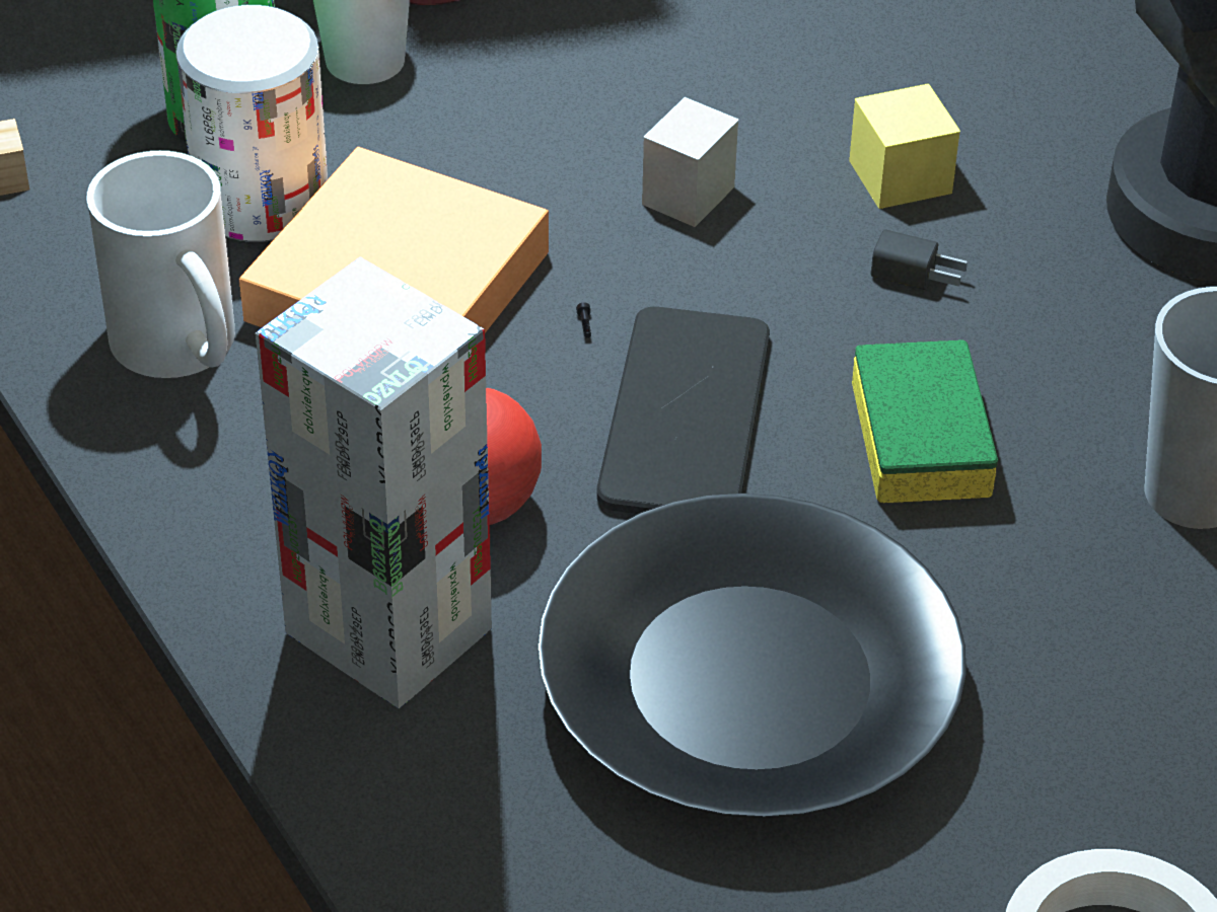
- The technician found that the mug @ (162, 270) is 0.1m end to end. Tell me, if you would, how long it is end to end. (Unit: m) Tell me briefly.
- You said it's 0.1m.
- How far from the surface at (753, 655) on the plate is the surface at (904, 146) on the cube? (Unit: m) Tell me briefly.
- Straight line: 0.3m.
